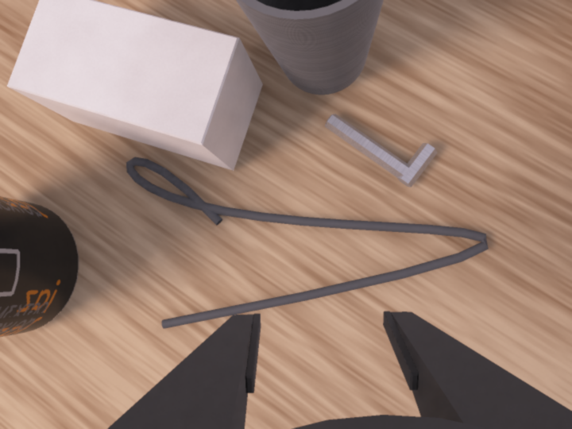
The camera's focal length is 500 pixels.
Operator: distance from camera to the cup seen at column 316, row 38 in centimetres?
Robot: 18.9 centimetres.
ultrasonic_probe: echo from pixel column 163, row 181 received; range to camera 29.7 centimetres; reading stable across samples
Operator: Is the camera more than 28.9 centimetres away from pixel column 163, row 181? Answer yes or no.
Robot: Yes.
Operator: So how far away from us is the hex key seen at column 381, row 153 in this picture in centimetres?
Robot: 27.2 centimetres.
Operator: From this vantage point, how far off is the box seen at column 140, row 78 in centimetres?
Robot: 24 centimetres.
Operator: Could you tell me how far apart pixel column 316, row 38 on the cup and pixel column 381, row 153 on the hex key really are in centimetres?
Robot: 9 centimetres.
